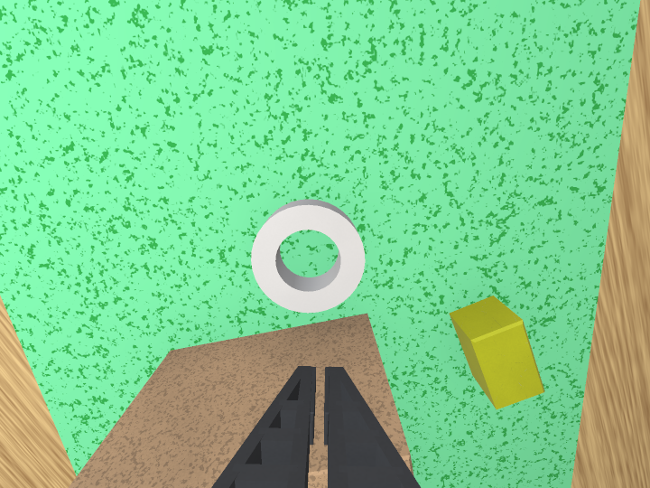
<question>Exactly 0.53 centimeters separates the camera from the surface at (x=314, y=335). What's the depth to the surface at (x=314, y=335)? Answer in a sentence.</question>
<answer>0.53 centimeters can't be right. It looks like about 17.4 centimeters.</answer>
